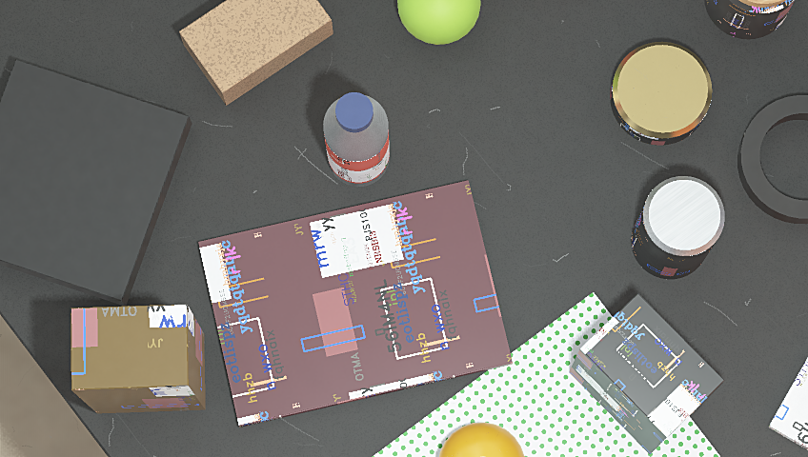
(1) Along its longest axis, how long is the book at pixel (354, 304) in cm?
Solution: 23 cm
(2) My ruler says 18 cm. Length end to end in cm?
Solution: 18 cm
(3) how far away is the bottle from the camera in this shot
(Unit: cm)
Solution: 152 cm
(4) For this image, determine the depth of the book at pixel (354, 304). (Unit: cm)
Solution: 160 cm
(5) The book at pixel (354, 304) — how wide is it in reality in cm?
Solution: 12 cm
